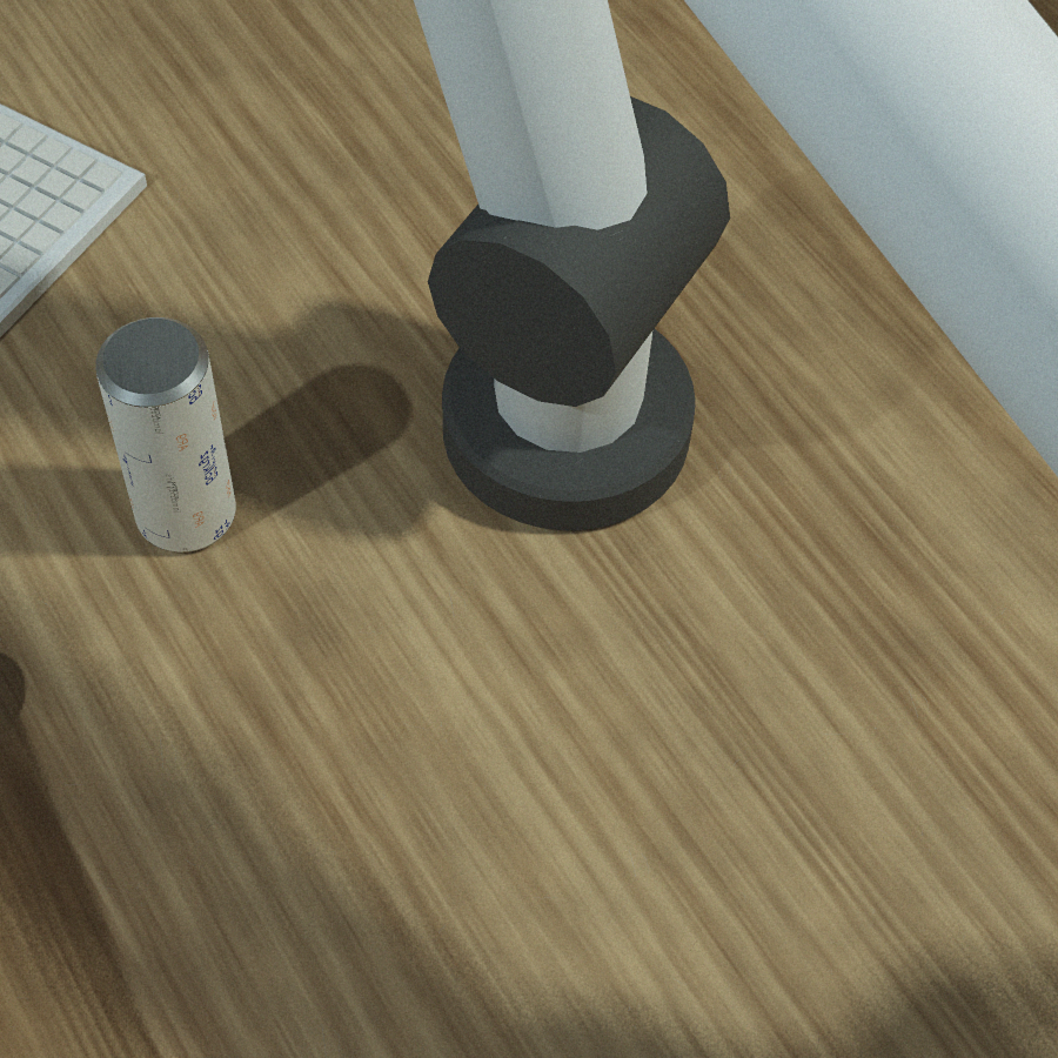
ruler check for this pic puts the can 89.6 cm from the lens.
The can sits 89.6 cm from the camera.
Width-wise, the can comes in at 5.2 cm.
